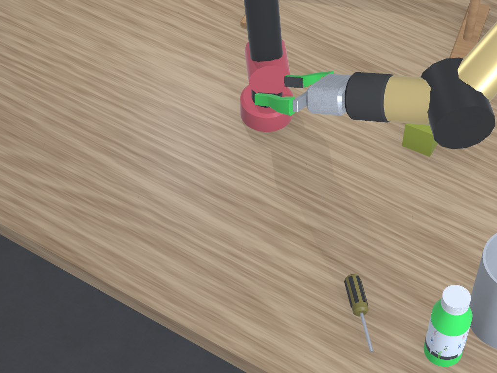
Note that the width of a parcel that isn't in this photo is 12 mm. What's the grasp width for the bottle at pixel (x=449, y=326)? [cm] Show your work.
Distance from the camera ~ 120.9 cm
Edge pixels: (430, 320), (468, 330)
Apparent span = sqrt((468 - 430)**2 + (330 - 320)**2) = 39 px
Focal length ~ 1120 px
Actual span = distance from the camera * apparent span / focal length = 120.9 * 39 / 1120 = 4.2 cm
